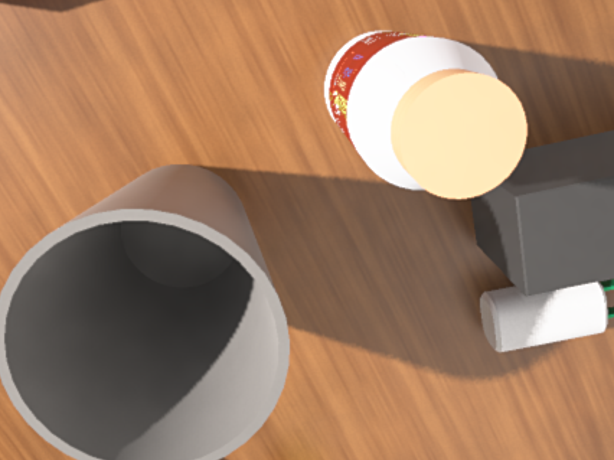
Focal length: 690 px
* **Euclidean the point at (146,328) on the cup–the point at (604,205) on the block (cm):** 16.6
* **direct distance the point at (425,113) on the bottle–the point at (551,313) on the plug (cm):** 15.3
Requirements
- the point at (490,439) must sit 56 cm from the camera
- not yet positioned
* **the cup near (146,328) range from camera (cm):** 25.6
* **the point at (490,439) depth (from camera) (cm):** 32.9
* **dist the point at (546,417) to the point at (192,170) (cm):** 20
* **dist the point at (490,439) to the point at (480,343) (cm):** 5
